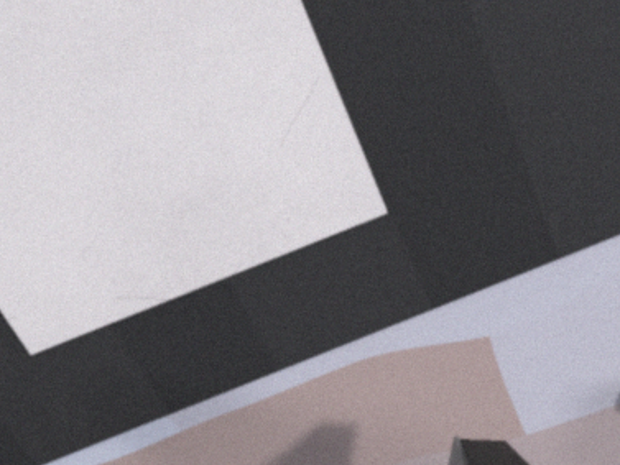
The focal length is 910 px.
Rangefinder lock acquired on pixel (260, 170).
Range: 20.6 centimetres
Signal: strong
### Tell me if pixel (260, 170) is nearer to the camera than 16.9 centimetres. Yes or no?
No.

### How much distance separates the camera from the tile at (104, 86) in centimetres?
19.4 centimetres.

